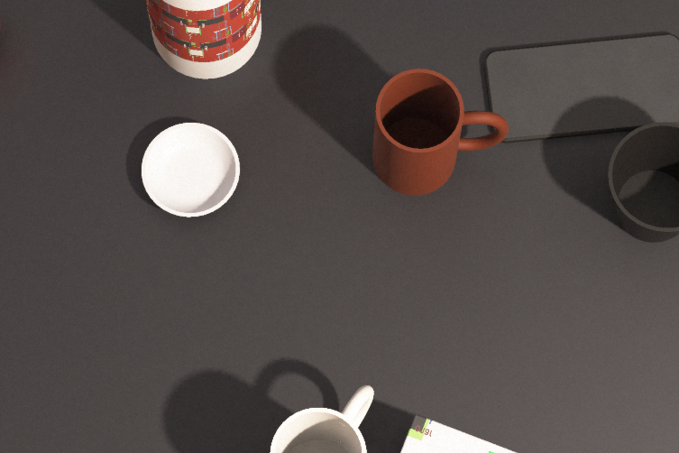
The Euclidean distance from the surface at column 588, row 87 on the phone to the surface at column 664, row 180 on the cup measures 0.09 m.
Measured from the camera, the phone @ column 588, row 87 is 1.99 m away.
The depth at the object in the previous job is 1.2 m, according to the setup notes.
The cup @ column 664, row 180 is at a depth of 1.98 m.
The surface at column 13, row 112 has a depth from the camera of 1.99 m.
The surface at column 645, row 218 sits 1.97 m from the camera.
